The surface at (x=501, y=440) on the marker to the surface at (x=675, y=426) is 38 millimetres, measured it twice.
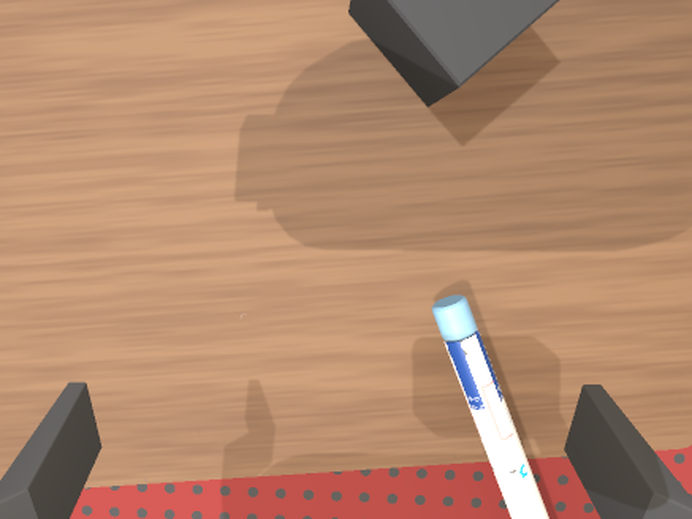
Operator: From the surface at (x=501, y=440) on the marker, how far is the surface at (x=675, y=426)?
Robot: 38 millimetres.
